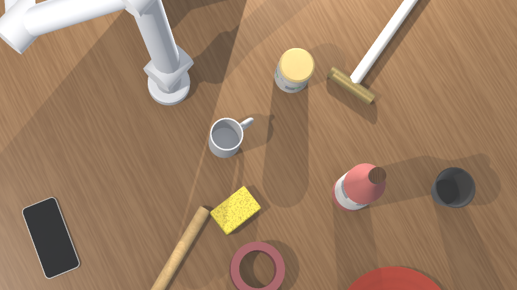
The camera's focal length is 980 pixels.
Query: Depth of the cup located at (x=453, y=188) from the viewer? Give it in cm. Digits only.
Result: 209
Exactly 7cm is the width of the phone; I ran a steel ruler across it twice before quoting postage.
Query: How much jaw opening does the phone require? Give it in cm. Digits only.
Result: 7
